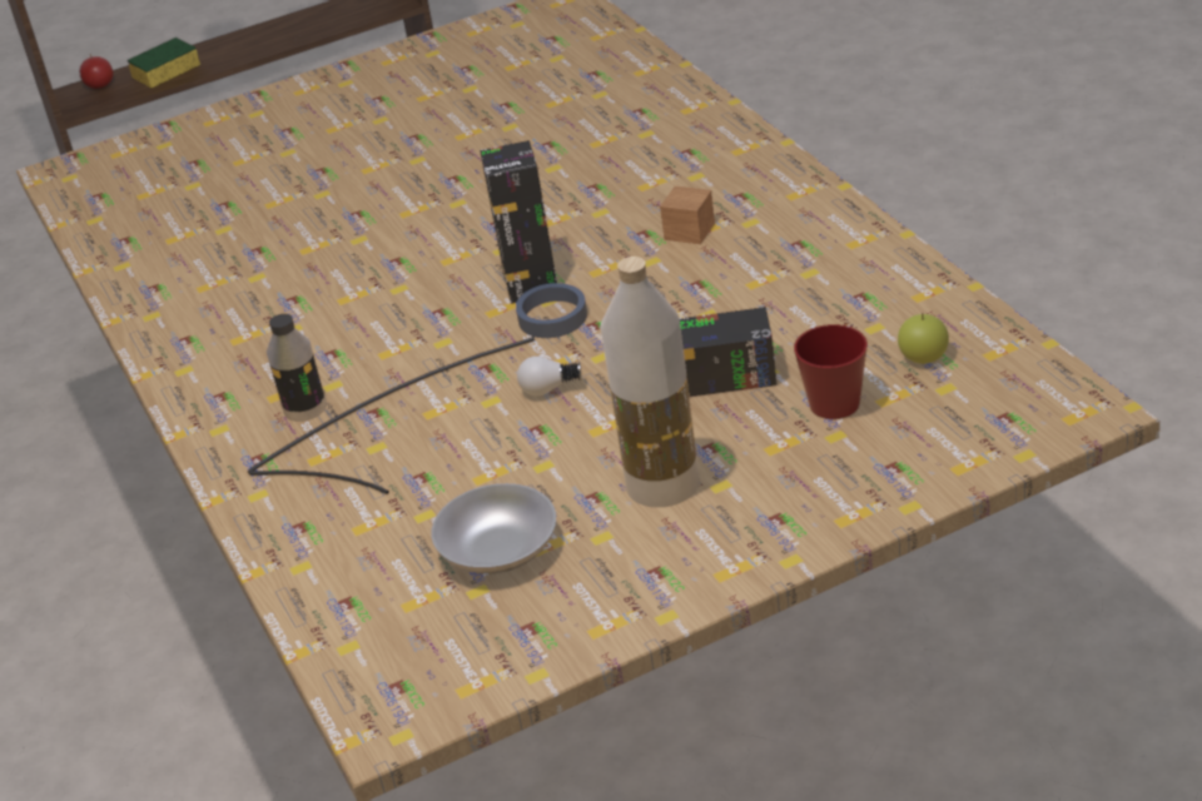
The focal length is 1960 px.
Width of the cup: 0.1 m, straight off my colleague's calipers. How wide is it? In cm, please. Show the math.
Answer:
Physical span ≈ 10.0 cm (given)
So the width is 10.0 cm.
